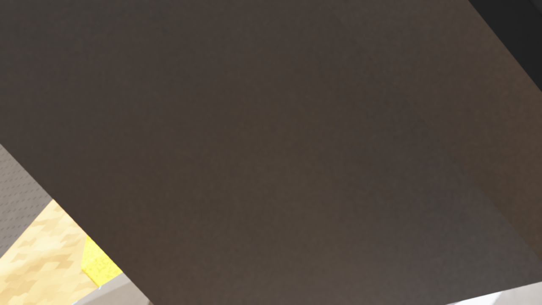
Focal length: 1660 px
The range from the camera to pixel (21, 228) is 437.7cm.
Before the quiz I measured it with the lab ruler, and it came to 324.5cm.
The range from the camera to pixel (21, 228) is 324.5cm.
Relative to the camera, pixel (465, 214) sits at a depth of 51.5cm.
